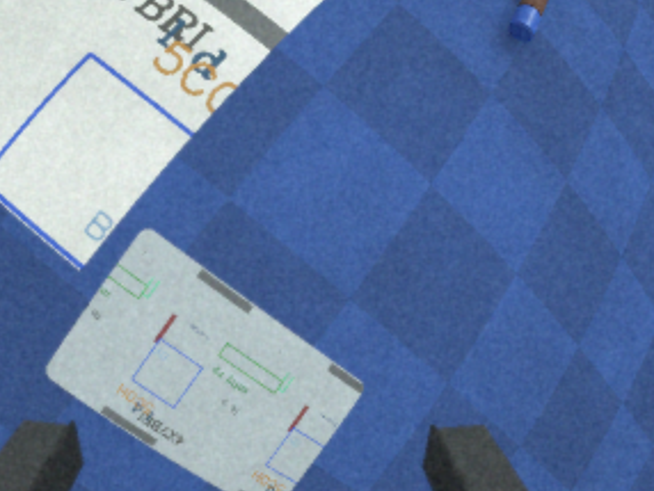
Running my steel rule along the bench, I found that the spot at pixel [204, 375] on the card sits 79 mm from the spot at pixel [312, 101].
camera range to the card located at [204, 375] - 118 mm
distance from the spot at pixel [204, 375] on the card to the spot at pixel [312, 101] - 79 mm
